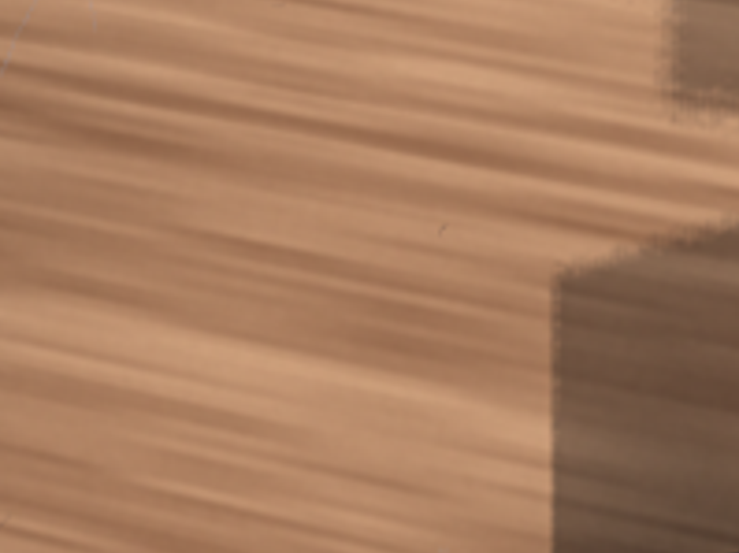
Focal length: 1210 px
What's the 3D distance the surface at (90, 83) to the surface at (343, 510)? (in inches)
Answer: Straight-line distance, the surface at (90, 83) to the surface at (343, 510): 3.7 inches.
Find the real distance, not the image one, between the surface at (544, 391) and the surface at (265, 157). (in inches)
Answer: Measured in 3D, the distance from the surface at (544, 391) to the surface at (265, 157) is 2.7 inches.
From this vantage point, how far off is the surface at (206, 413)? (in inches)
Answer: The z-distance from the camera to the surface at (206, 413) is 9.2 inches.
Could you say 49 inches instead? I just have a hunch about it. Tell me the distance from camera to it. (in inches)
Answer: The camera is separated from the surface at (206, 413) by 9.2 inches.
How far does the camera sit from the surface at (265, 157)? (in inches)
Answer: The depth of the surface at (265, 157) is 9.4 inches.
